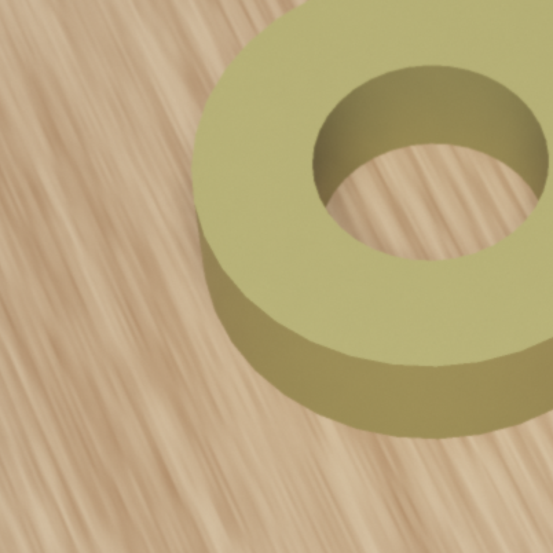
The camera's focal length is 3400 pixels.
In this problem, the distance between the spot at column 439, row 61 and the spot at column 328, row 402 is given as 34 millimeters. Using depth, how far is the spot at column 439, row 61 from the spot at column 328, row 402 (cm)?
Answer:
According to the information above, 3.4 cm.
